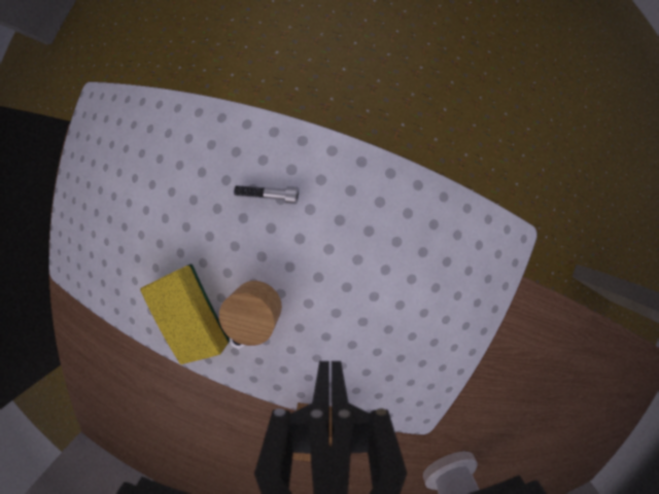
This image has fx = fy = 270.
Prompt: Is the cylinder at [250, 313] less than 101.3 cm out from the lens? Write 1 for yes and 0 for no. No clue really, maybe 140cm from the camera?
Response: 1

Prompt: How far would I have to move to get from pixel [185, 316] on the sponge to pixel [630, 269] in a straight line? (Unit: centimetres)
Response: 270.3 cm

